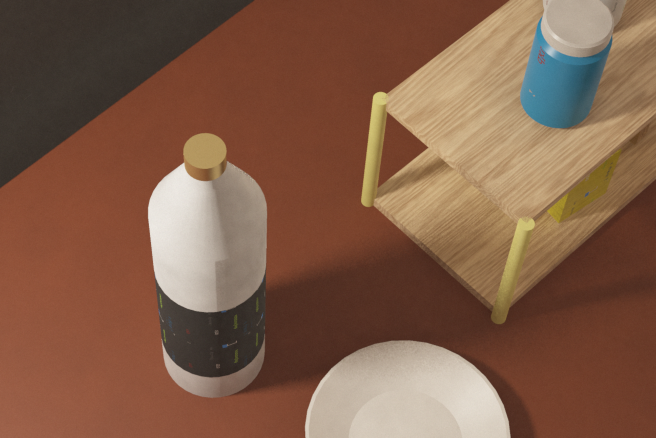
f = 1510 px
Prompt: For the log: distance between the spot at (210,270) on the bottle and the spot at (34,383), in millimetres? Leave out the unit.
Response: 270

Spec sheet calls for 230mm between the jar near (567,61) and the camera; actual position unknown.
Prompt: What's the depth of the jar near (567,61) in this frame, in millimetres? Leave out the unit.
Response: 1179

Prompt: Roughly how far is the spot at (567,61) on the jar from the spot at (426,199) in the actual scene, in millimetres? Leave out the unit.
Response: 259

